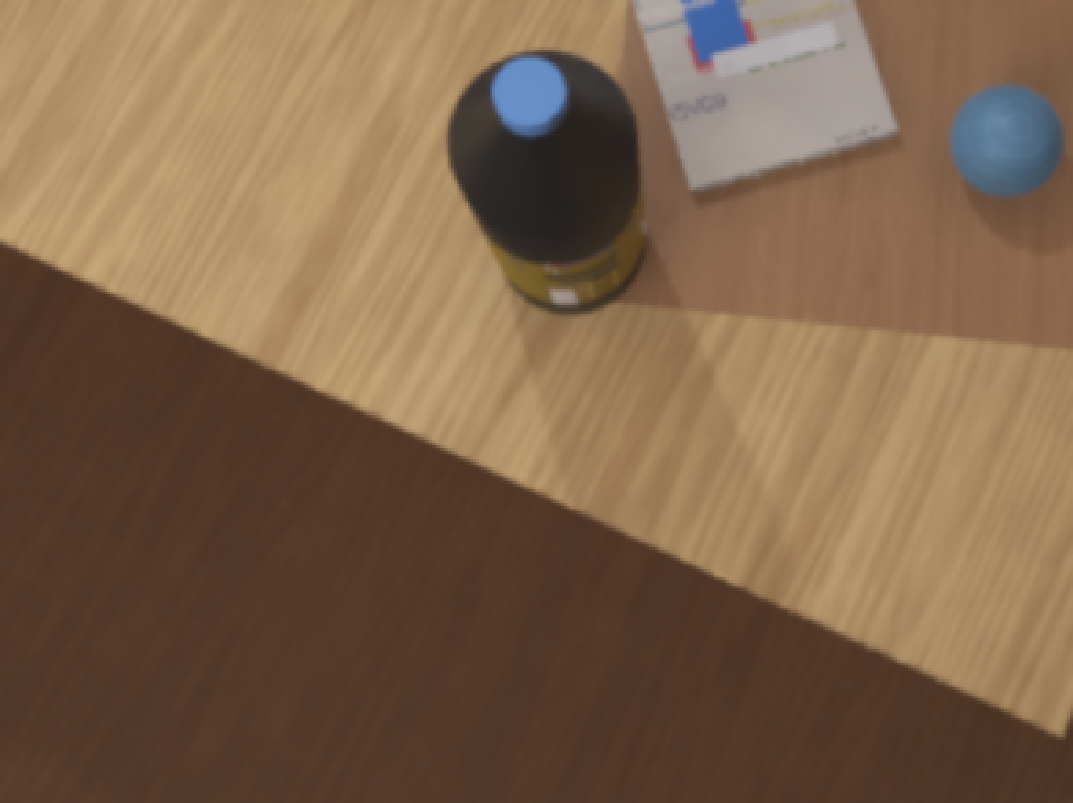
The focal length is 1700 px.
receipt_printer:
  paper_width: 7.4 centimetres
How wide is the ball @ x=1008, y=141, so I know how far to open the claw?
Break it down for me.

Distance from the camera ≈ 98.4 cm
Endpoints: (950, 141), (1063, 141)
Size in the image = 1063 - 950 = 113 px
Physical size = distance from the camera × size in the image / focal length = 98.4 × 113 / 1700 = 6.5 cm
